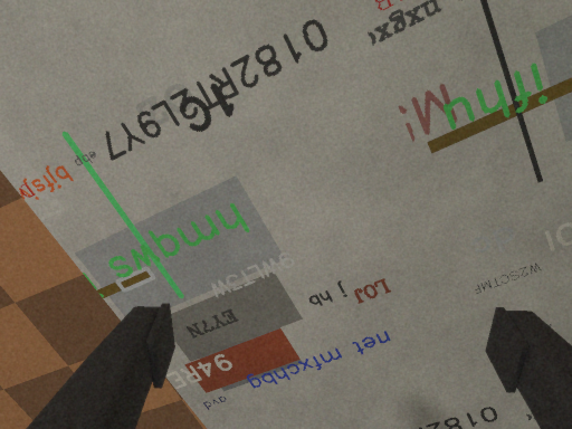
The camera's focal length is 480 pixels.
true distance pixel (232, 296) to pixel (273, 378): 47 millimeters.
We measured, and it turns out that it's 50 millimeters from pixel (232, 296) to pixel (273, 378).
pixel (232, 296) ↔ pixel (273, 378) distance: 50 millimeters.
